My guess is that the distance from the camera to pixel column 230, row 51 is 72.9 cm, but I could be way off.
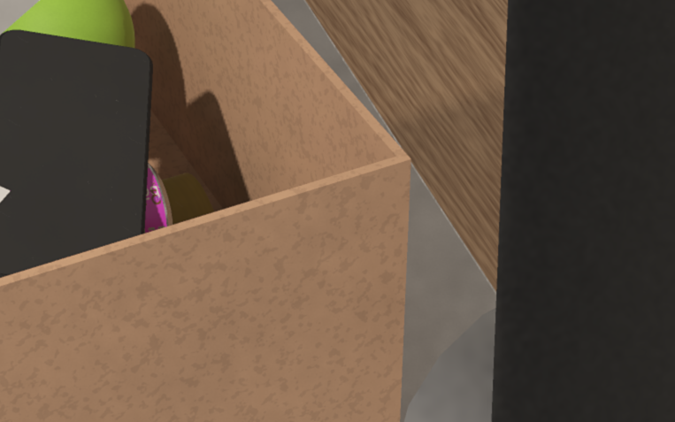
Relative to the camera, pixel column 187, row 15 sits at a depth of 93.7 cm.
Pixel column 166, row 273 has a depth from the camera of 71.3 cm.
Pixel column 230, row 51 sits 89.3 cm from the camera.
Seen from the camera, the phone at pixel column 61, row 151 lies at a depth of 81 cm.
